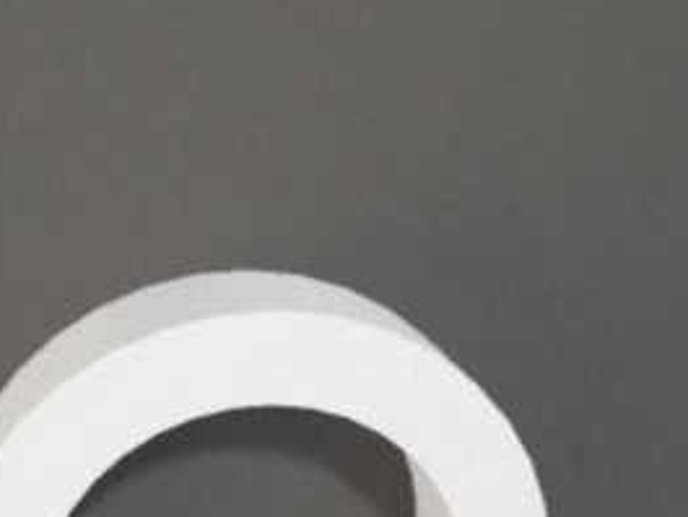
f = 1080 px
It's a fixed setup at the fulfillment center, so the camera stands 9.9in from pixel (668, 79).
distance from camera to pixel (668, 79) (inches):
9.9
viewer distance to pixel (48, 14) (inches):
8.3
